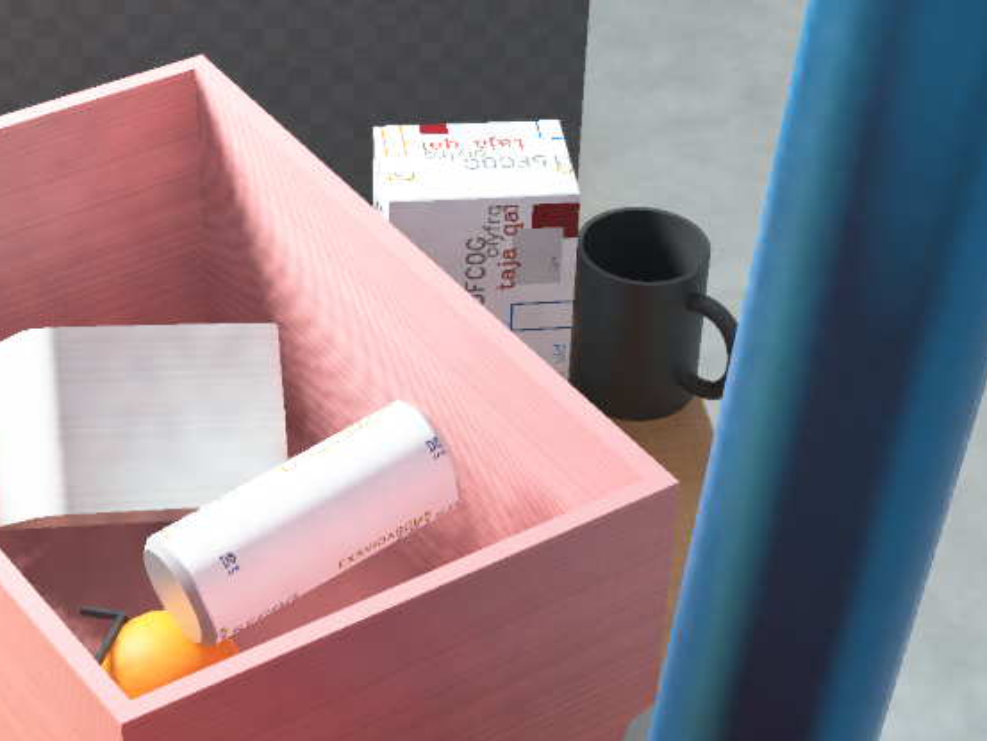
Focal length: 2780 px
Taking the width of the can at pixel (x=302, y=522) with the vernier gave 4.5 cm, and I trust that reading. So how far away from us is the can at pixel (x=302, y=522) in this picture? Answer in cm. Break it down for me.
Actual size = 4.5 cm (as stated)
Edges: (273, 468), (334, 575)
Size in pixels = √((334 − 273)² + (575 − 468)²) = 123 px
Distance = focal length × actual size / size in pixels = 2780 × 4.5 / 123 = 101.7 cm
